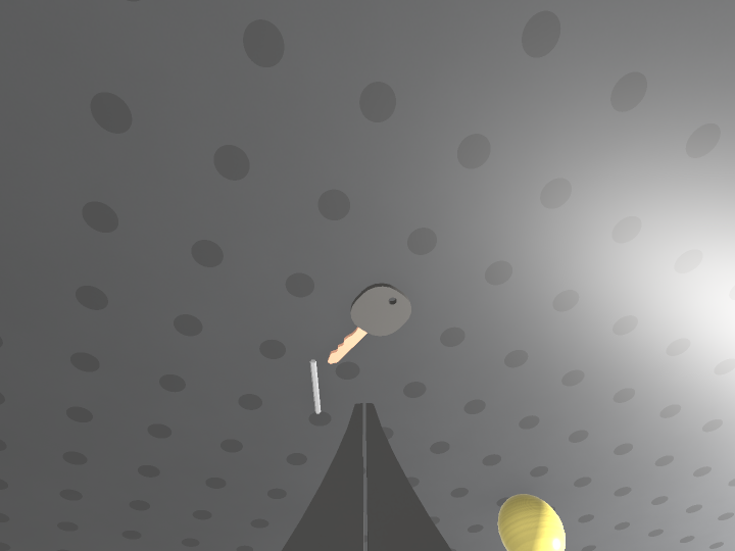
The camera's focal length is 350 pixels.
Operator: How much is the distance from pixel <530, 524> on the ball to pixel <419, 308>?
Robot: Around 18 cm.
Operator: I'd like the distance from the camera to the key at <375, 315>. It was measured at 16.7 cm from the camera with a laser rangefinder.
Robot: No need to estimate: it's 16.7 cm.
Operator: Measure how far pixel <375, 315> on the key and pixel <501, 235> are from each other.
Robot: It comes to 6.7 cm.
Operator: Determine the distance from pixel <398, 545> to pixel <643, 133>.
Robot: It comes to 16.3 cm.
